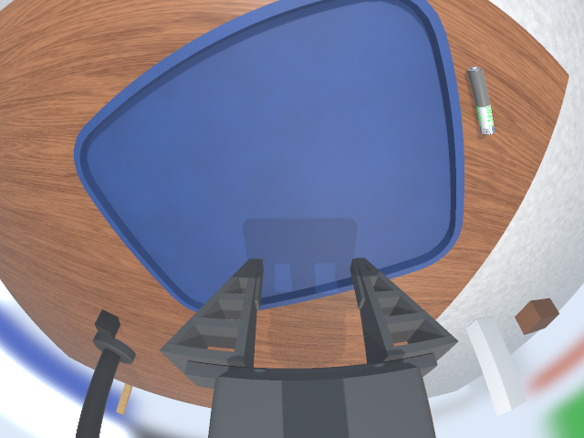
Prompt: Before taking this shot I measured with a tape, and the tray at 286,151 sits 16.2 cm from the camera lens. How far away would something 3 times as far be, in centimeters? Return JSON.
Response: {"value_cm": 48.6}

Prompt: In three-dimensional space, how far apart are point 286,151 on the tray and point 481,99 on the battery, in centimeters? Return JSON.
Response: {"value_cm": 14.7}

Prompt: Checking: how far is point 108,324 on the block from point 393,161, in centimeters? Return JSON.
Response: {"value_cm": 45.1}

